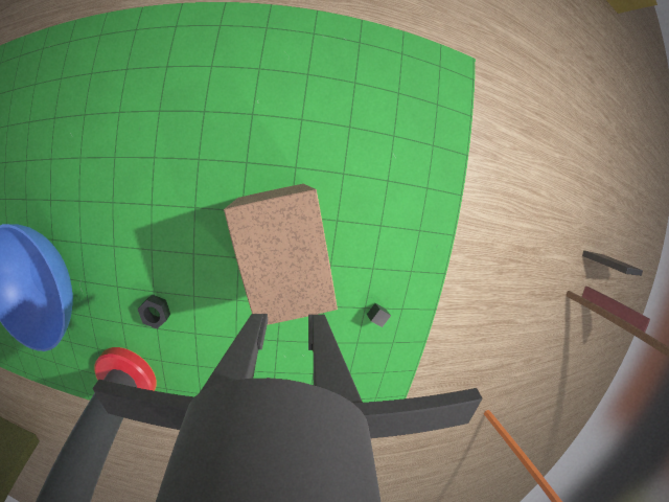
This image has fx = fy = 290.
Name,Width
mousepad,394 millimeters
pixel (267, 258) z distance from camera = 211 millimeters
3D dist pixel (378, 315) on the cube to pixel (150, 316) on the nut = 265 millimeters
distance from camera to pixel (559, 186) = 1304 millimeters
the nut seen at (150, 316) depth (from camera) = 286 millimeters
